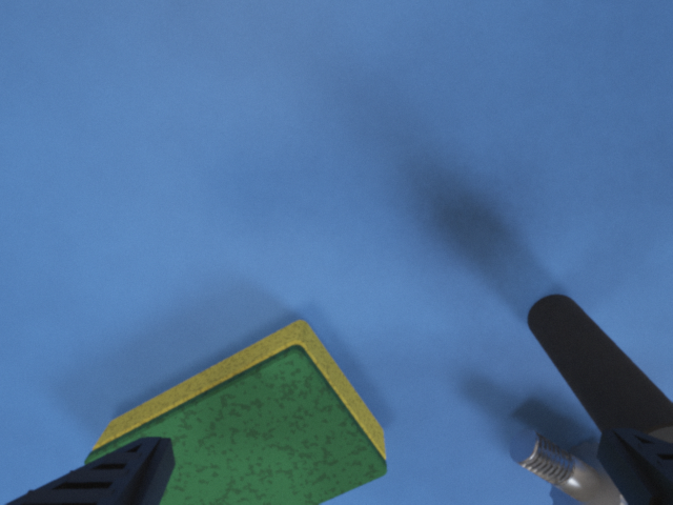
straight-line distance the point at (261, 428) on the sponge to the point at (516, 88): 162 mm
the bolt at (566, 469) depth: 202 mm
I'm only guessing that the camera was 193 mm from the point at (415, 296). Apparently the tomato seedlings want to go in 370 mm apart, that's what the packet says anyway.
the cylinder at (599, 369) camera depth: 154 mm
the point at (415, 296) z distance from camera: 203 mm
